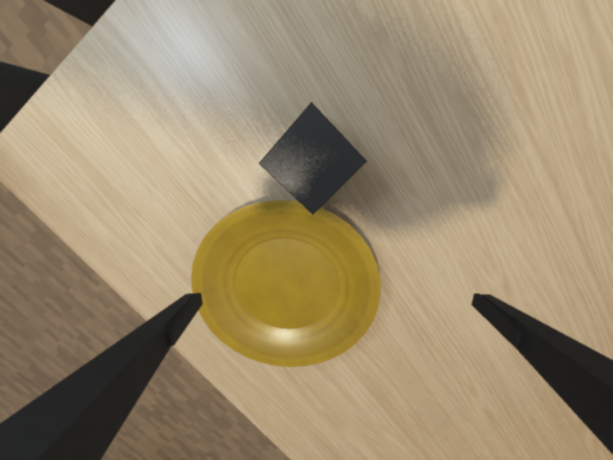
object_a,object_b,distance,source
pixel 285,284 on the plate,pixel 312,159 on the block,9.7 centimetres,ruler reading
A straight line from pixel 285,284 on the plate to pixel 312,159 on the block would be 9.7 centimetres long.
